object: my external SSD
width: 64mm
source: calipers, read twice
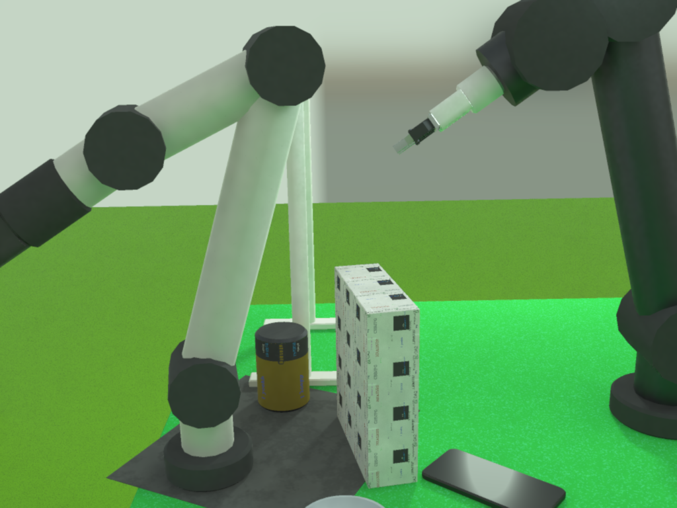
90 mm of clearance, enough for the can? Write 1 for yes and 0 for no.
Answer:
1
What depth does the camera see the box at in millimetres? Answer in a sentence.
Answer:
The z-distance from the camera to the box is 834 mm.
